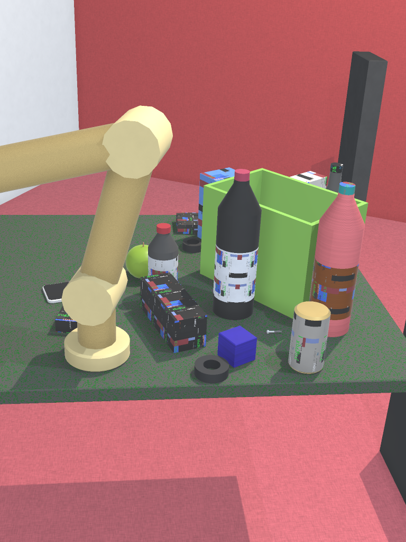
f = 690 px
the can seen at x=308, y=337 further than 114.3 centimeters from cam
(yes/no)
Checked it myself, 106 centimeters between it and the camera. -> No.
